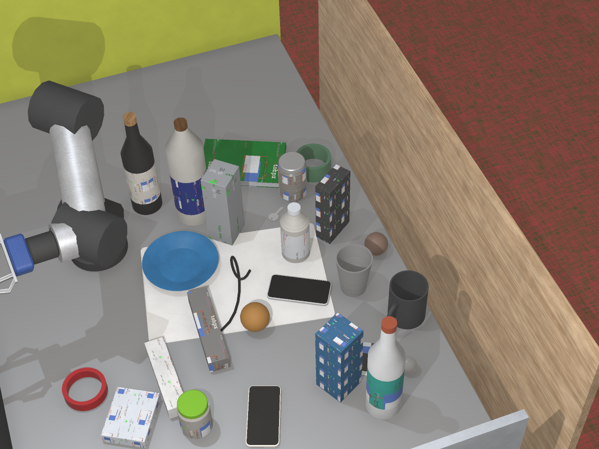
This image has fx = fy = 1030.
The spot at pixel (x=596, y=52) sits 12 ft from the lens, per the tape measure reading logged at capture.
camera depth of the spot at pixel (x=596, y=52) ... 12 ft.
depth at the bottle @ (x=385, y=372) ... 6 ft.
